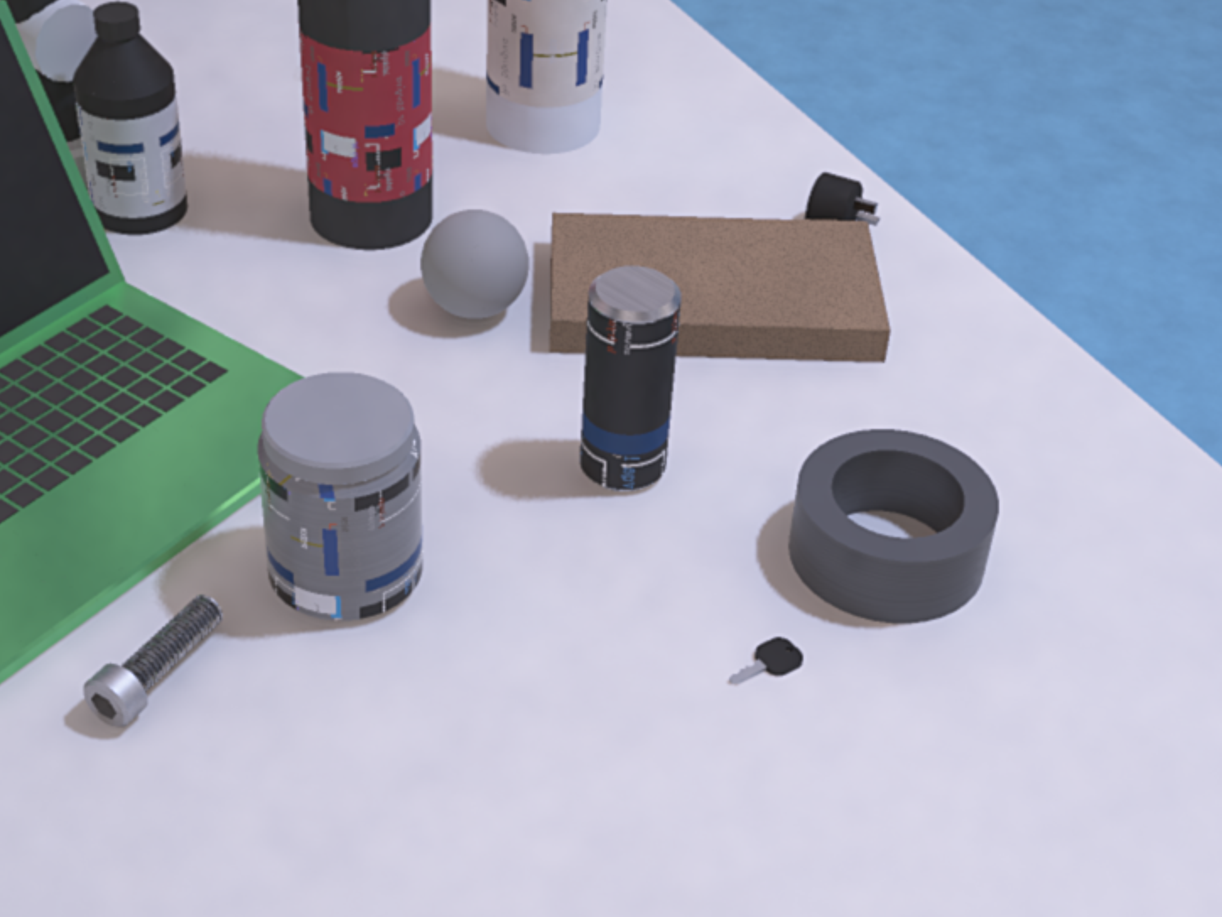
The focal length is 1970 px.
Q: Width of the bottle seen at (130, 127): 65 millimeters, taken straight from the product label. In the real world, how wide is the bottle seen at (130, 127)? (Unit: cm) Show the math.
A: True size ~ 6.5 cm, as given
Answer: 6.5 cm
